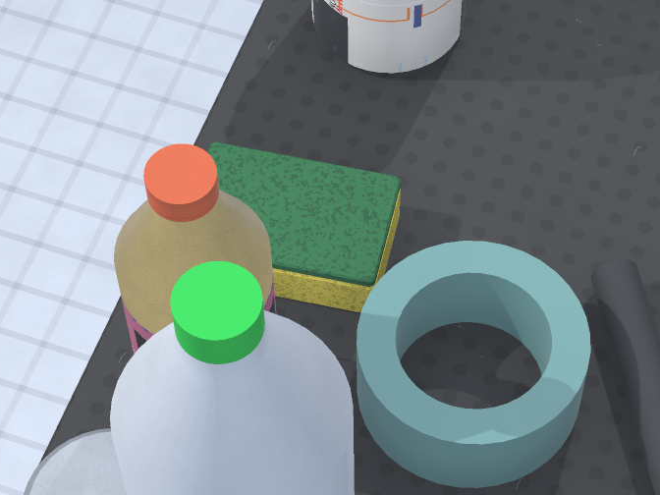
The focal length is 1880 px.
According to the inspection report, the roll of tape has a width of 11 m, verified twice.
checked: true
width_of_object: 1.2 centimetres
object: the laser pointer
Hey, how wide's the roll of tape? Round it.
11 m can't be right. It looks like about 11 centimetres.
